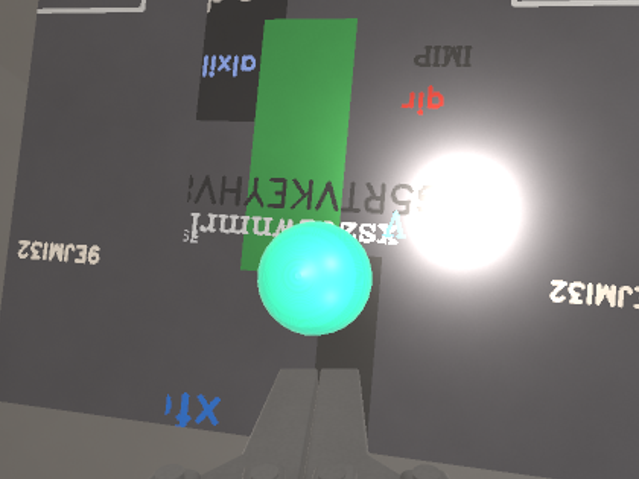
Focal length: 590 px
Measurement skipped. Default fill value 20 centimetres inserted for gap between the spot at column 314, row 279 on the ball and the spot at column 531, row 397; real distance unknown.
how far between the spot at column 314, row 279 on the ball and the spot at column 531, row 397 around 8.9 centimetres
